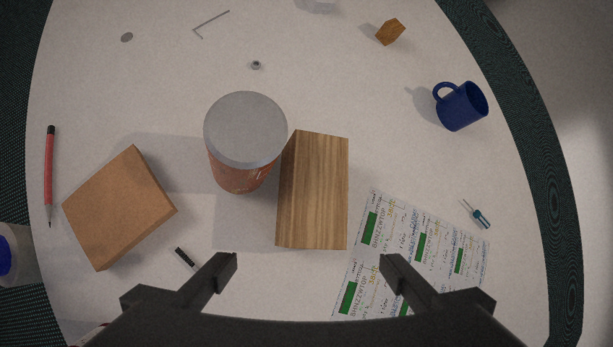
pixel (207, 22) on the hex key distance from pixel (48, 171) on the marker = 31.8 centimeters
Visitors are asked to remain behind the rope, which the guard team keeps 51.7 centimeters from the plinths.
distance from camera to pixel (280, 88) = 33.9 centimeters
